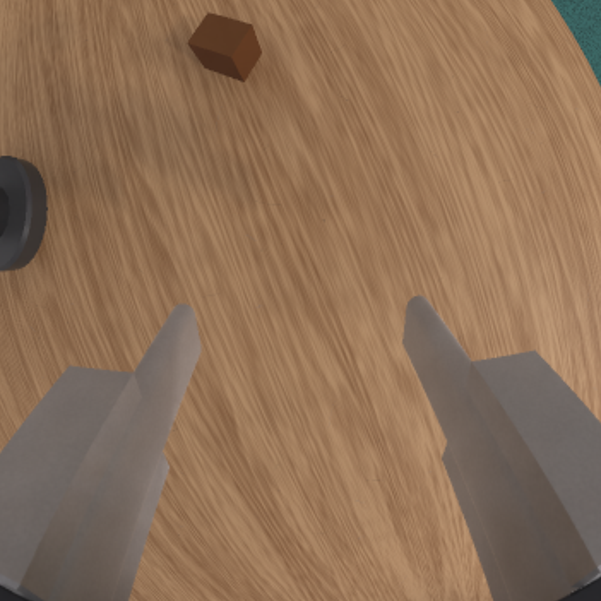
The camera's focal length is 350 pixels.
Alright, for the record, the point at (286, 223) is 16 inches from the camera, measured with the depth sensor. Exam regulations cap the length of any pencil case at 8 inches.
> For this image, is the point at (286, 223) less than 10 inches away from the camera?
No
